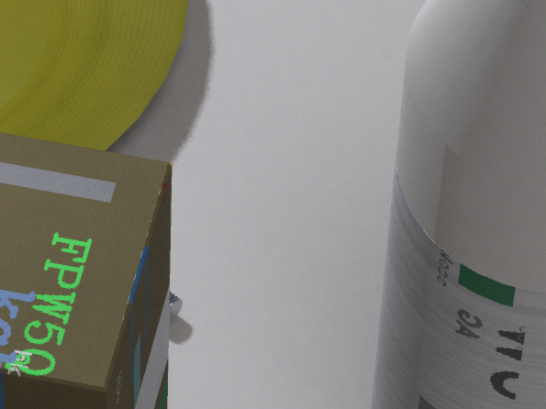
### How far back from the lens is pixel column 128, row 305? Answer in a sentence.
That's 82.7 cm.

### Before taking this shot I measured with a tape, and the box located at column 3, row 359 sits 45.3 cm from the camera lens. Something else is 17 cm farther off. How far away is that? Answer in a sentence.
It works out to 62.3 cm.

